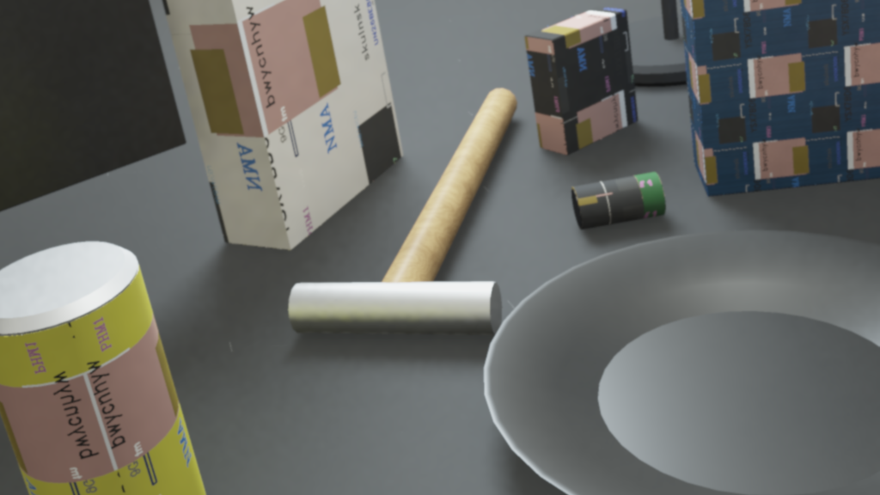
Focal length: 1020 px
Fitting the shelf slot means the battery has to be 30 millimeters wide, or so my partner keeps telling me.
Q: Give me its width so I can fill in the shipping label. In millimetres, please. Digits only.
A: 25
